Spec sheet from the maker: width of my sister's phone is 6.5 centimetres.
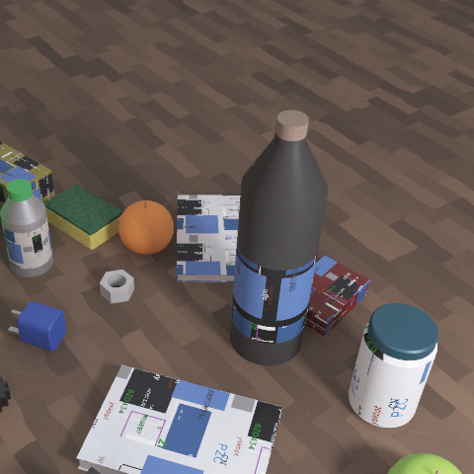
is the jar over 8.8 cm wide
No
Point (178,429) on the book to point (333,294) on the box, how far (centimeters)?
27.1 cm
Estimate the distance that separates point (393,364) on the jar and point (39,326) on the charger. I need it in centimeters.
39.6 cm
